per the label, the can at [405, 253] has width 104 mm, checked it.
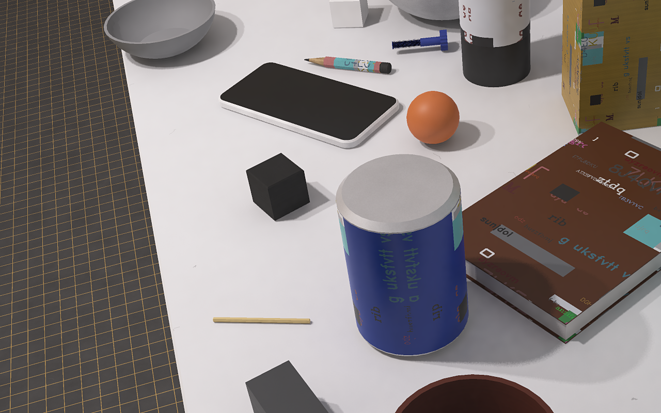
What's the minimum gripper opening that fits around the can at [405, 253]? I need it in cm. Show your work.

Actual size: about 10.4 cm (as stated)
Answer: 10.4 cm
